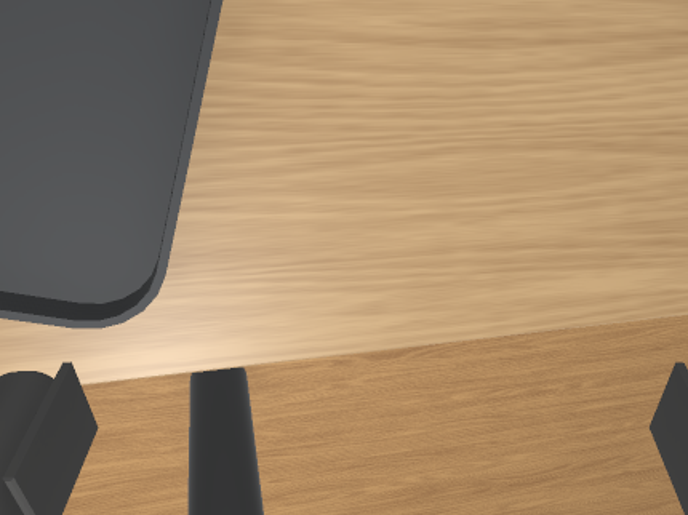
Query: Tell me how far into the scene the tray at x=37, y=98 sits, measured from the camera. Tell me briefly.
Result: I'd say 10.1 inches.
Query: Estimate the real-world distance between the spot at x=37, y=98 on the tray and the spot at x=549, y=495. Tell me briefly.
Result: Roughly 52.4 inches.
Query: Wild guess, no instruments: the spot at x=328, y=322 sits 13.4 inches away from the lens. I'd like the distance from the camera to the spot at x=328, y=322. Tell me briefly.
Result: I'd estimate 12.7 inches.
